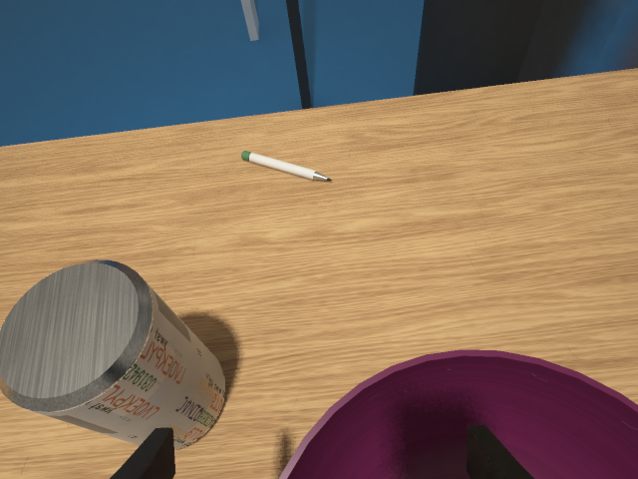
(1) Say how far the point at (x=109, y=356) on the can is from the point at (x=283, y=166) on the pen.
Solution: 235 millimeters
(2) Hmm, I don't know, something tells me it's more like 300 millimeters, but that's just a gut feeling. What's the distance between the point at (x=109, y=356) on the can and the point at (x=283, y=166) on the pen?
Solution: 235 millimeters
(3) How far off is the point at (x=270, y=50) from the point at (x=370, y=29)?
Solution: 499 millimeters
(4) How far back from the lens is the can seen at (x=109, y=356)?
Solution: 166 millimeters
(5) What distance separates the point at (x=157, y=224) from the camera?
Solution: 355 millimeters
